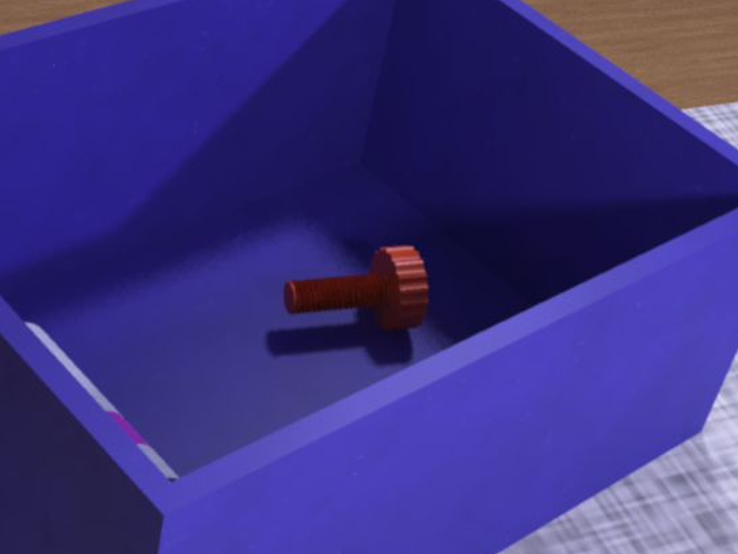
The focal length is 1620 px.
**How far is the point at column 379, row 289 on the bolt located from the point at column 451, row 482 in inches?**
8.1 in

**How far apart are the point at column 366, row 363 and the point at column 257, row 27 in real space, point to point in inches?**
7.9 in

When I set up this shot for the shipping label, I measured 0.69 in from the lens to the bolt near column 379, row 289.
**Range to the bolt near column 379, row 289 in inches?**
0.69 in can't be right. It looks like about 36.5 in.

